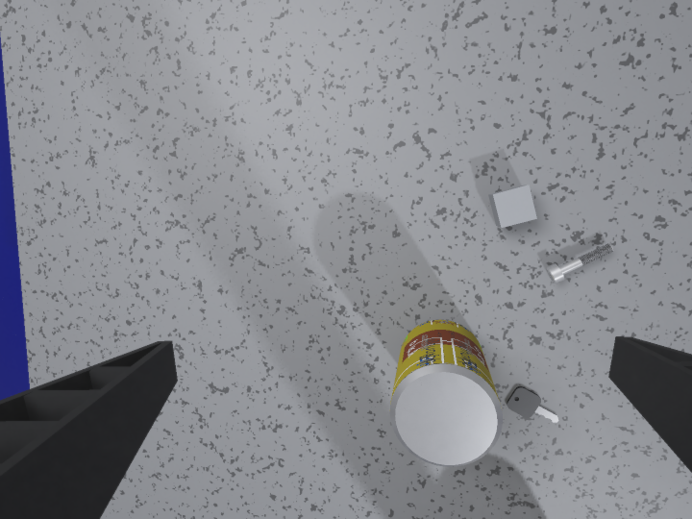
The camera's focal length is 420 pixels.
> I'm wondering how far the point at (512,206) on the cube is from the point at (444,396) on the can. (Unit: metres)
0.156 metres
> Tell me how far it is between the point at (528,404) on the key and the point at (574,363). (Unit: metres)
0.053 metres
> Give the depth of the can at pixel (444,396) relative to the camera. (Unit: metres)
0.277 metres
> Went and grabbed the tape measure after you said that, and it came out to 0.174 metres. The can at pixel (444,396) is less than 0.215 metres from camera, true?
yep
